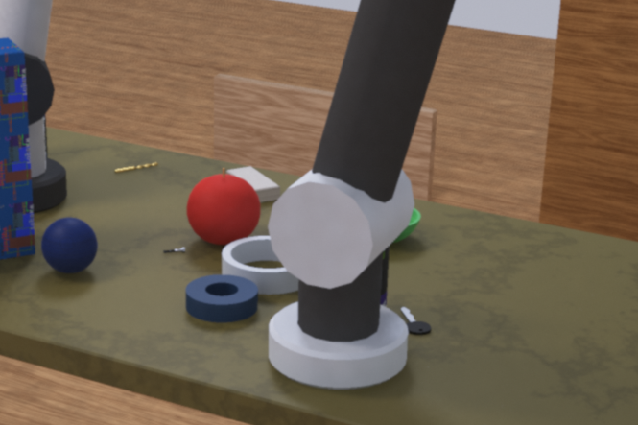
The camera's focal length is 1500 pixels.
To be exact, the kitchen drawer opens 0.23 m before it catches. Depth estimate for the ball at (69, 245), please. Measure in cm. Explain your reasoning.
Real span ≈ 5.5 cm
Edge pixels: (41, 245), (97, 245)
Span in the image = 97 − 41 = 56 px
Distance = focal length × real span / span in the image = 1500 × 5.5 / 56 = 147.3 cm
